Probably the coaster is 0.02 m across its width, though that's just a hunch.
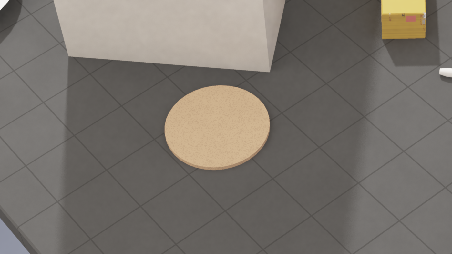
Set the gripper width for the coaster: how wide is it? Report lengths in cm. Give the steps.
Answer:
Depth: about 126.7 cm
Edges: (166, 138), (268, 116)
Size in the image = sqrt((268 - 166)^2 + (138 - 116)^2) = 104 px
Focal length: about 1380 px
Real size = depth * size in the image / focal length = 126.7 * 104 / 1380 = 9.5 cm
